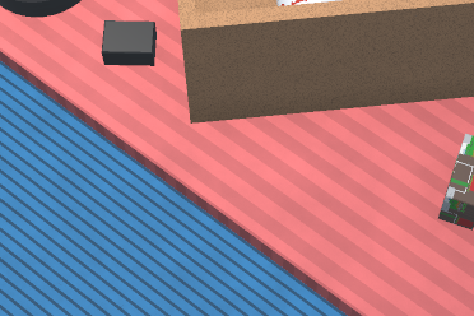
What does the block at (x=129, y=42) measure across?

about 49 mm

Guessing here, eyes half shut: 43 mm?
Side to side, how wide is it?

about 49 mm

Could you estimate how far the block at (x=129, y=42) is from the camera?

about 1115 mm

